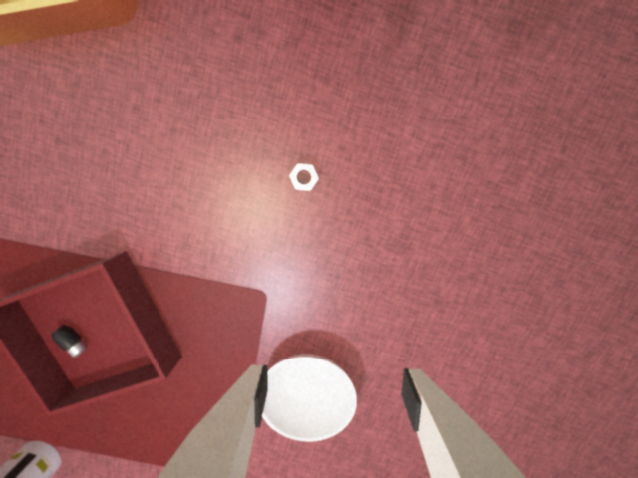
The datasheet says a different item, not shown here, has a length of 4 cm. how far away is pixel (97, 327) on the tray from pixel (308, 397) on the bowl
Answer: about 27.5 cm
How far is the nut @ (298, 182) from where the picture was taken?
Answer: about 35.9 cm
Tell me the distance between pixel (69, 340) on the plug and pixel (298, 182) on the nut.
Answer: about 33 cm
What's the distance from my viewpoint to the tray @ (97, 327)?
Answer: about 42.1 cm
